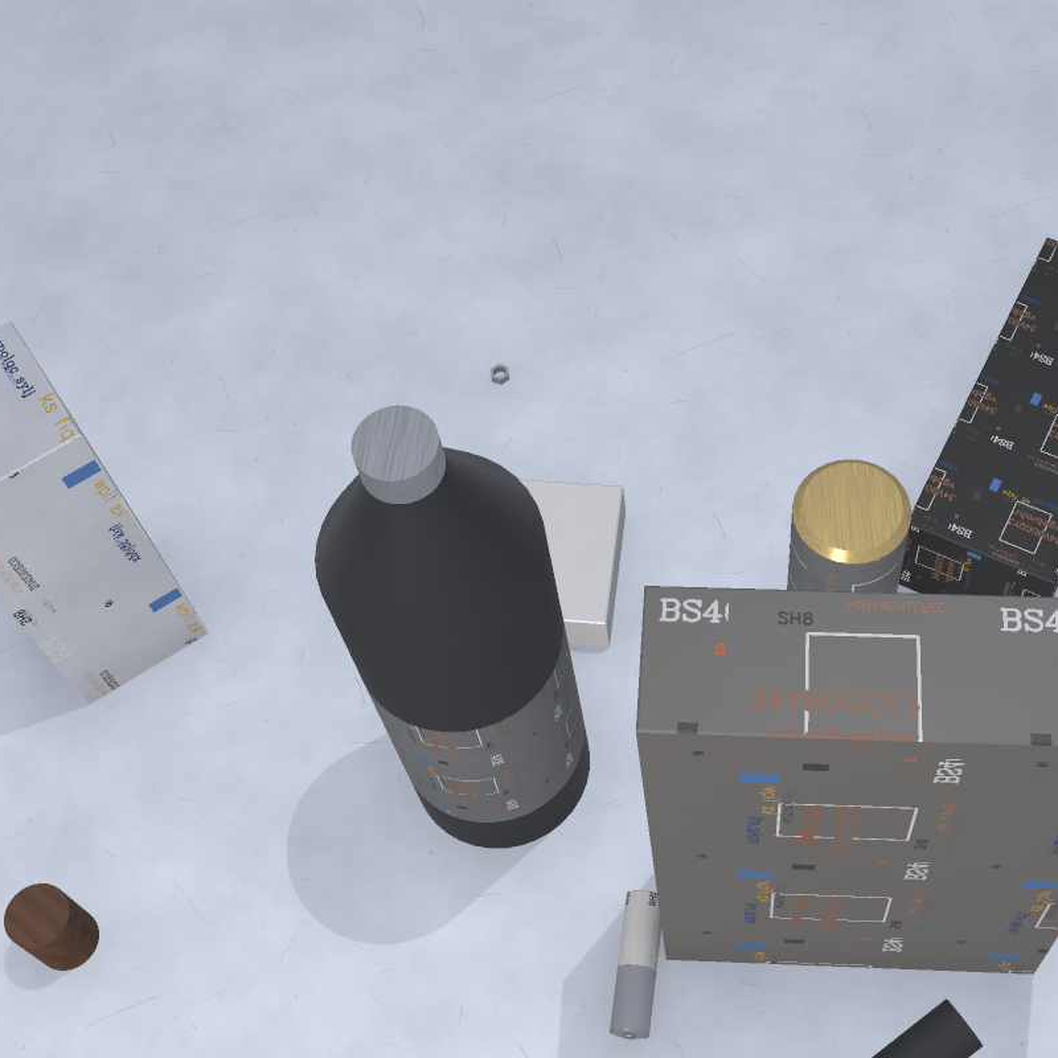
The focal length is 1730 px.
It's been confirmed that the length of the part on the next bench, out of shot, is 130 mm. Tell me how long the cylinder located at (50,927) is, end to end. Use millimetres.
47 mm
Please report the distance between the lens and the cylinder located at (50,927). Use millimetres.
788 mm
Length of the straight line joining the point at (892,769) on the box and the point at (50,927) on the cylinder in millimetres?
426 mm
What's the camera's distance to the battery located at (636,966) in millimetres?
794 mm
